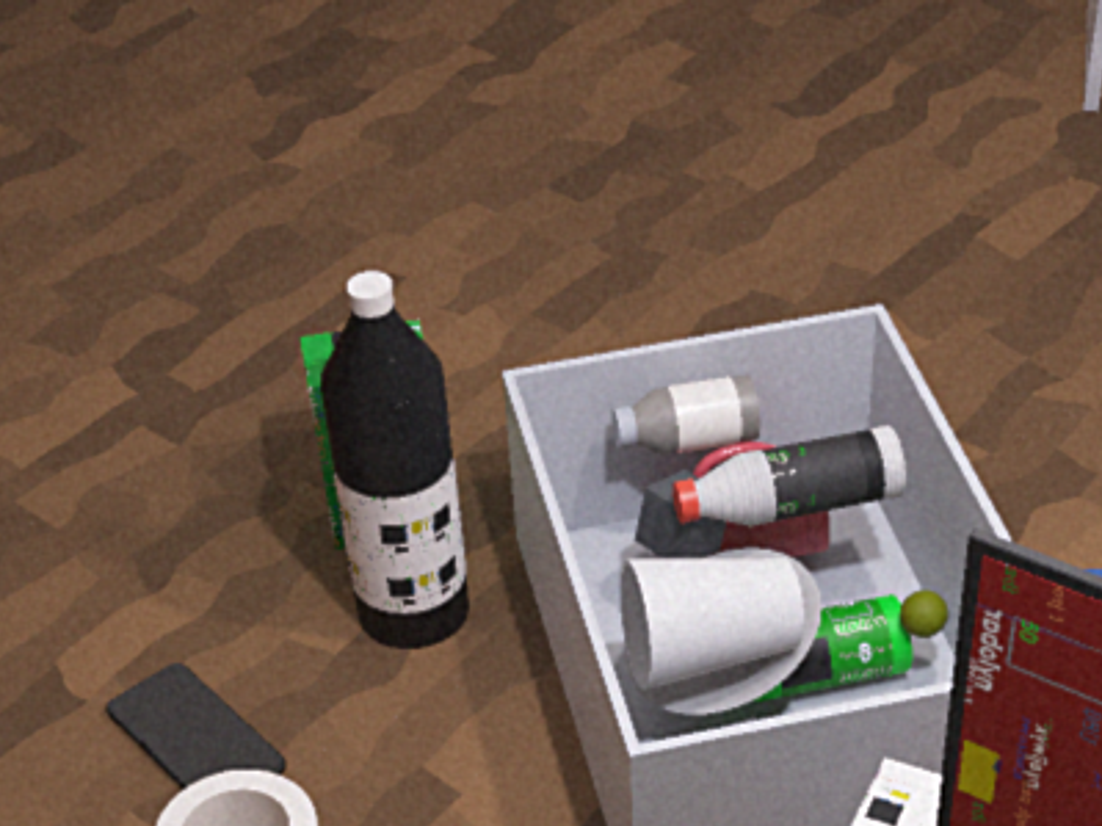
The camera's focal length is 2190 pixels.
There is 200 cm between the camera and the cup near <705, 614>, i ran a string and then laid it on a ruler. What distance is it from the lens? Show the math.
Depth = 200.0 cm (given)
There's nothing to calculate: the depth is 200.0 cm.
